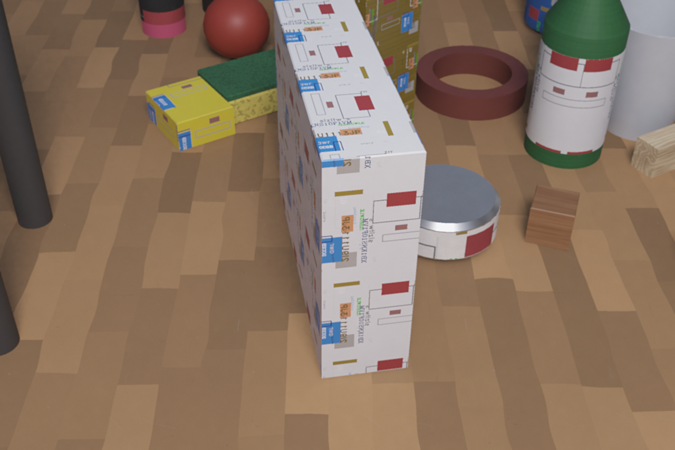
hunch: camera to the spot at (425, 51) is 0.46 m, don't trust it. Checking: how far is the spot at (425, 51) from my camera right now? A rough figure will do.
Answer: 0.92 m.
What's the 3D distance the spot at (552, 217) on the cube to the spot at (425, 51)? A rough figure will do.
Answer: 0.33 m.
